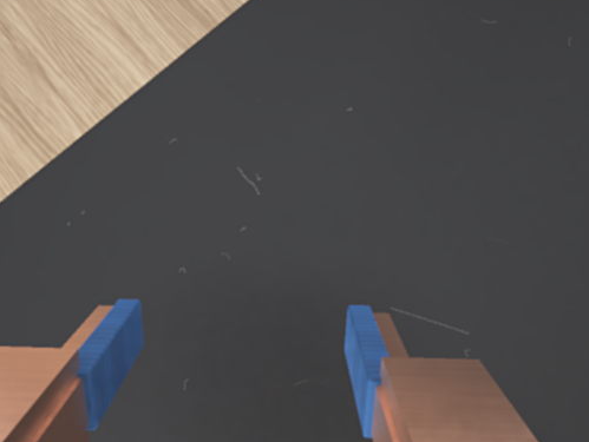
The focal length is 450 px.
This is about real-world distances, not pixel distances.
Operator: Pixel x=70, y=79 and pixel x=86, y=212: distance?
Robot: Pixel x=70, y=79 and pixel x=86, y=212 are 111.6 cm apart.
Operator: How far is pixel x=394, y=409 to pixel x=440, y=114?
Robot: Between pixel x=394, y=409 and pixel x=440, y=114, the distance is 13.3 cm.
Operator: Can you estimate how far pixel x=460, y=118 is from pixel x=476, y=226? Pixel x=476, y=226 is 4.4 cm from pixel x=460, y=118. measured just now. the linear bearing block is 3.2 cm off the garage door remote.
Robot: Pixel x=476, y=226 and pixel x=460, y=118 are 4.4 cm apart.
